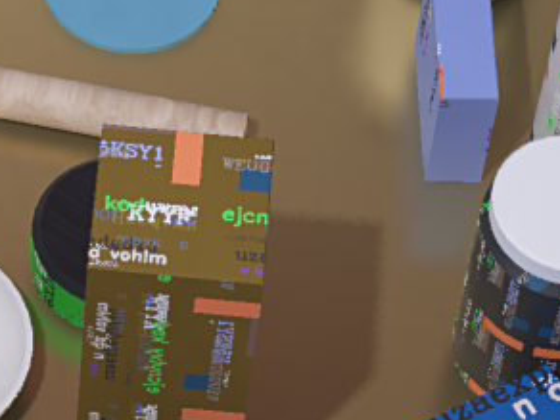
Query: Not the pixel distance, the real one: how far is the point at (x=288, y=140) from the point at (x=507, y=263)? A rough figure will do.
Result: 0.2 m
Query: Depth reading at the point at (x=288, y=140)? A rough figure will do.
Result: 1.9 m
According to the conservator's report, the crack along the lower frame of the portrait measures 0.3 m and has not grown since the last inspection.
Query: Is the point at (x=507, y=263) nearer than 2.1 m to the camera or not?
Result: Yes
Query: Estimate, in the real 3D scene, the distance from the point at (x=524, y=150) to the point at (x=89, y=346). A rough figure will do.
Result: 0.2 m
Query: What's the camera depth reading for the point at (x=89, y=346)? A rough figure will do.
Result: 1.6 m
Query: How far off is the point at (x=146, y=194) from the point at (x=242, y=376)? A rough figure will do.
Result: 0.1 m
